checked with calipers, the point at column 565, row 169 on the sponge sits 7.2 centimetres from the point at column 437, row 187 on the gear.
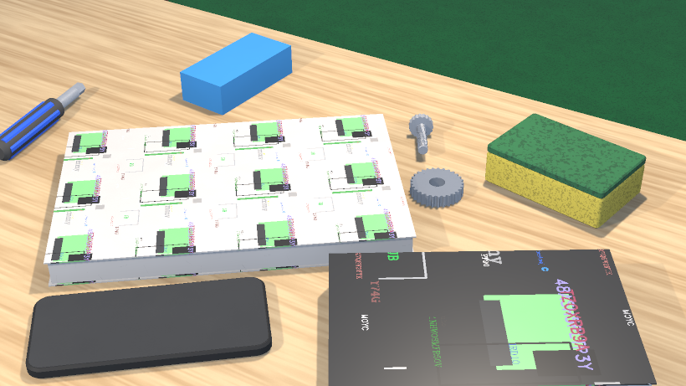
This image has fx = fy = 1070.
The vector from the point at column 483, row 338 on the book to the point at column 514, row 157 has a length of 15.2 centimetres.
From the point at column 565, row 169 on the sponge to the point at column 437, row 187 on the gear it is 7.2 centimetres.
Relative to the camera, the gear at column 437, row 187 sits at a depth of 60.6 centimetres.
